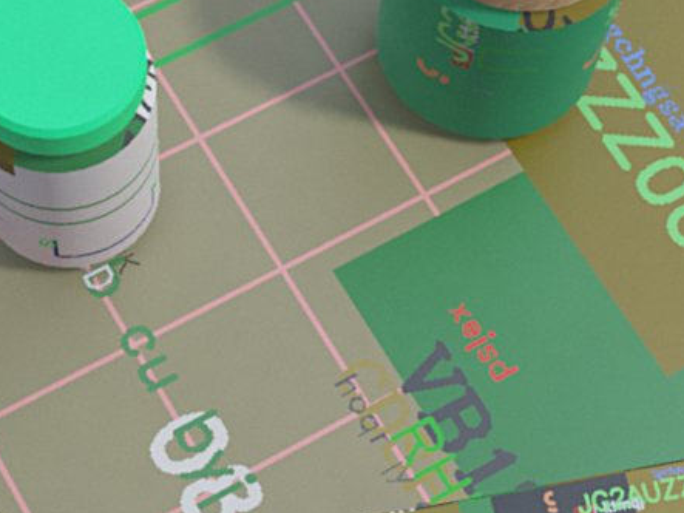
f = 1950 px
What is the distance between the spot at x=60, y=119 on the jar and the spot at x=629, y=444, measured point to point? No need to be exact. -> 0.22 meters
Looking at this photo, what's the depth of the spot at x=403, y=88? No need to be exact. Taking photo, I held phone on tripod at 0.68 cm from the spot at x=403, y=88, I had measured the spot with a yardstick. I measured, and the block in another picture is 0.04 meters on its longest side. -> Roughly 0.68 meters. The 0.68 cm figure must have the wrong number or unit.
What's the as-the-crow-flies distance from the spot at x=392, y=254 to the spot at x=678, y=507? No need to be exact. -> I'd say 0.15 meters.
